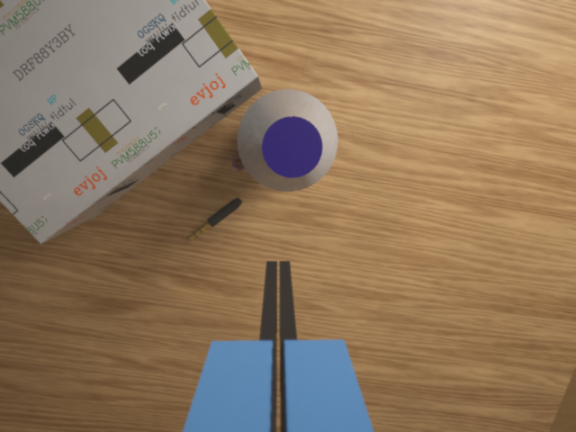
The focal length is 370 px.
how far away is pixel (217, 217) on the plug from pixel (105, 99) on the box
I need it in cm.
About 15.8 centimeters

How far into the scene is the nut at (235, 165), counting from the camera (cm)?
About 38.5 centimeters

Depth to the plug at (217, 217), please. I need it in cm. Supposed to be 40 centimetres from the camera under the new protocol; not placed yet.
About 39.5 centimeters

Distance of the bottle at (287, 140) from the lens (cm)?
About 18.2 centimeters

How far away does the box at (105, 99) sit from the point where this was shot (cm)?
About 28.1 centimeters

